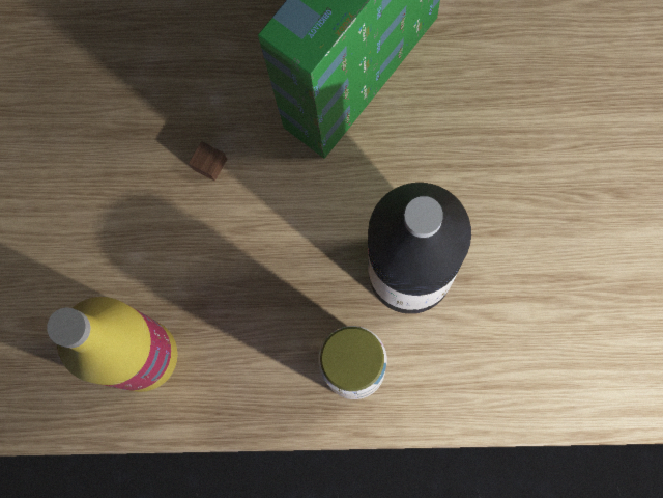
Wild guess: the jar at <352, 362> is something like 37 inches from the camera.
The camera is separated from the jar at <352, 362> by 41.7 inches.
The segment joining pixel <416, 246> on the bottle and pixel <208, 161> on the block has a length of 13.8 inches.
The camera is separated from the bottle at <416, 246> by 37.1 inches.
